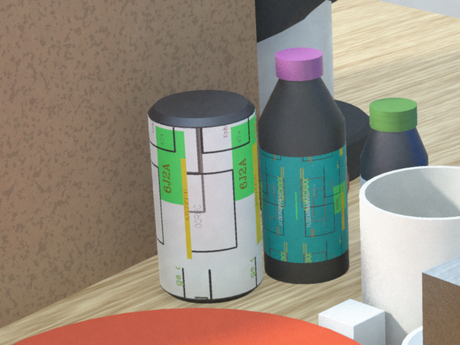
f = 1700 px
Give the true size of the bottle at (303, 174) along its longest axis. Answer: It measures roughly 15.1 cm.
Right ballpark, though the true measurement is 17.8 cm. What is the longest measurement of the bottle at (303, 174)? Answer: Using the given value, 17.8 cm.
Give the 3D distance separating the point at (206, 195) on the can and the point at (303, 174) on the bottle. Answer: It comes to 7.8 cm.
